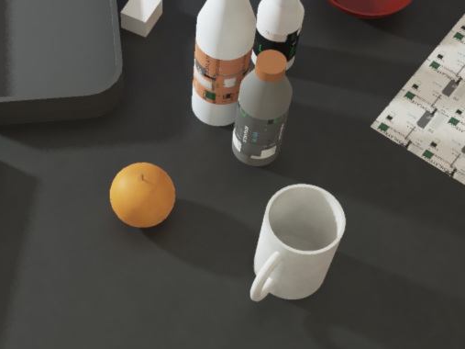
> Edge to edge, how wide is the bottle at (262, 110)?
5.1 centimetres
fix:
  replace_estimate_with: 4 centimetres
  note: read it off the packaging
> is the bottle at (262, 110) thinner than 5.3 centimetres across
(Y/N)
Y
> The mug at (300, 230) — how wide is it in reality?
5.5 centimetres
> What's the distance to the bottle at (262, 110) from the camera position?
65.6 centimetres
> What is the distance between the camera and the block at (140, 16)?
77.8 centimetres
